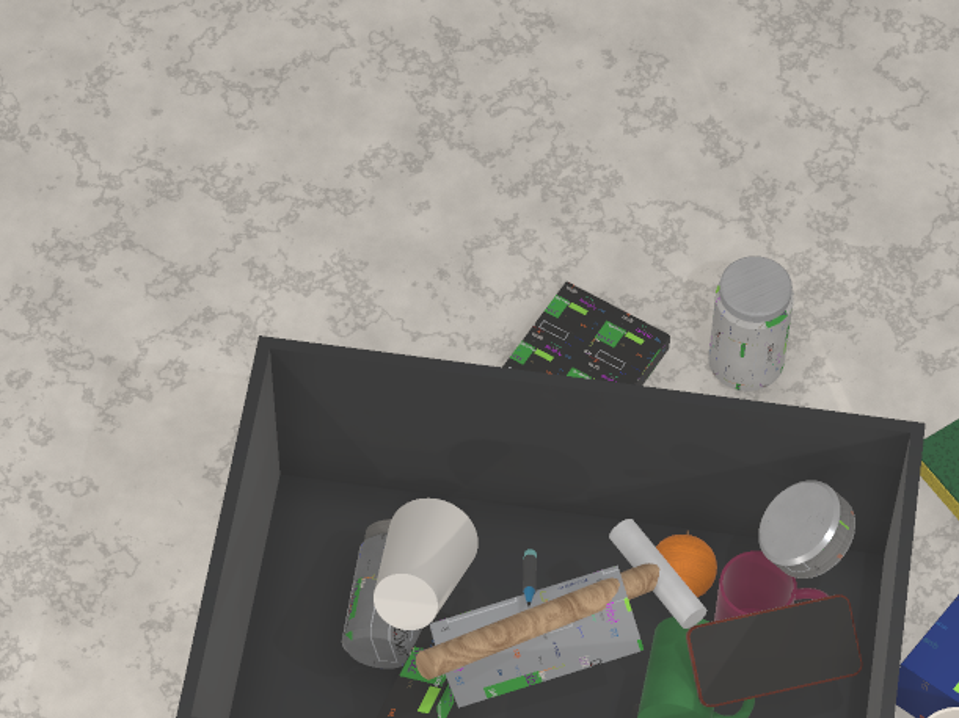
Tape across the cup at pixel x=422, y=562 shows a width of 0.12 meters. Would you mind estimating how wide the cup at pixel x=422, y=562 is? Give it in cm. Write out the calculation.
True size = 12.0 cm (from the question)
So the width is 12.0 cm.
